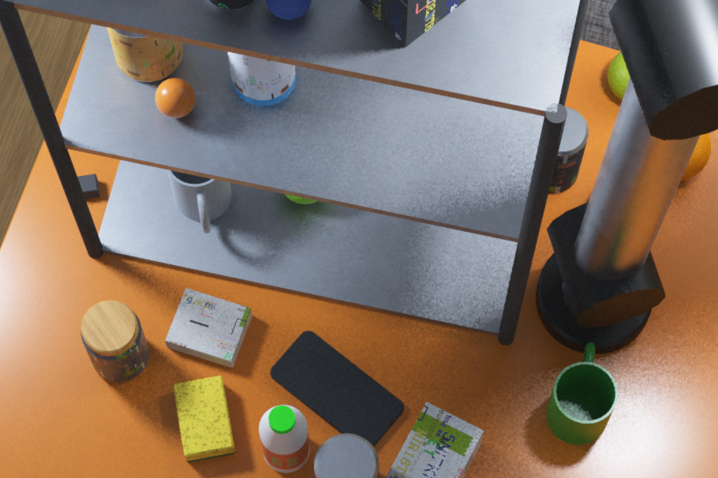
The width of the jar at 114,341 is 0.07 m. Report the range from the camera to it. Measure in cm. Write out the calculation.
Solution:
Actual size ≈ 7.0 cm (given)
Opposite edges: (87, 352), (142, 330)
Size in the image = sqrt((142 - 87)^2 + (352 - 330)^2) = 59 px
Focal length ≈ 1860 px
Depth = focal length * actual size / size in the image = 1860 * 7.0 / 59 = 220.7 cm
